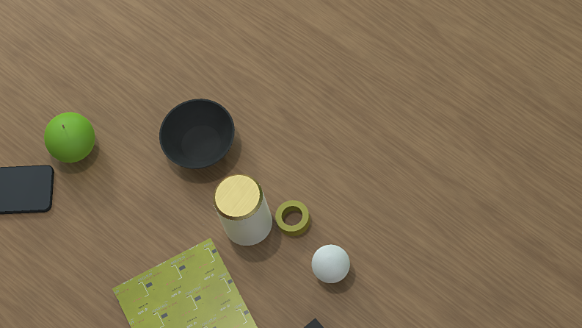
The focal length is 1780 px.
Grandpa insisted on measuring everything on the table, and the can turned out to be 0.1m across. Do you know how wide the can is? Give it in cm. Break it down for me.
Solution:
True size ≈ 10.0 cm (given)
There's nothing to calculate: the width is 10.0 cm.
